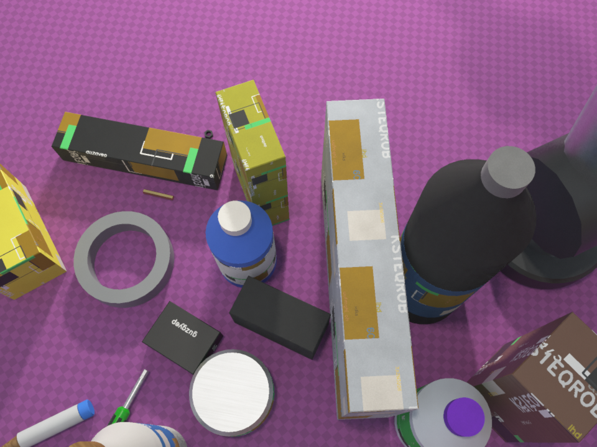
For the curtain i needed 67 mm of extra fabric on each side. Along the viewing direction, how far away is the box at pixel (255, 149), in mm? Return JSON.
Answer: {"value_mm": 550}
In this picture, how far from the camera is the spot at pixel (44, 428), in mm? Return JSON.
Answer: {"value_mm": 610}
